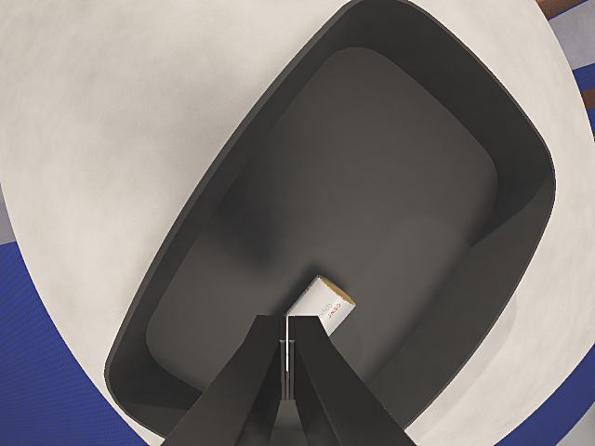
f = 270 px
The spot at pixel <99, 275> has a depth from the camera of 5.6 in.
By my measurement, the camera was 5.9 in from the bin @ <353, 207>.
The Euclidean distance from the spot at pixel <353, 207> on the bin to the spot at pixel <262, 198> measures 2 in.
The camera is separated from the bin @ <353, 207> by 5.9 in.
